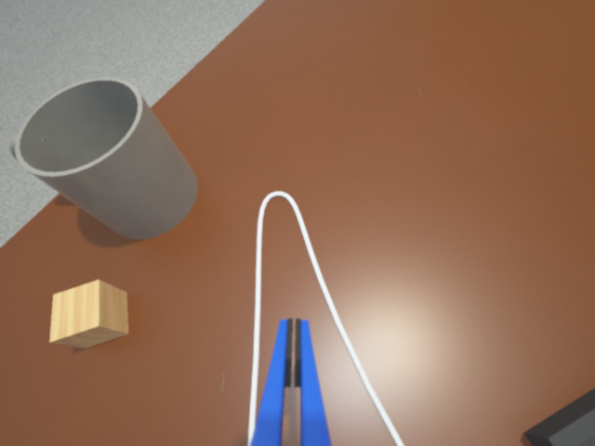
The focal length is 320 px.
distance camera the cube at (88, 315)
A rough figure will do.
21 cm

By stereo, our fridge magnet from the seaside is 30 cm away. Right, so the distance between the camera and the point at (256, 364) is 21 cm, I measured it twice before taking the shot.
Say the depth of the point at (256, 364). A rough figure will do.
21 cm

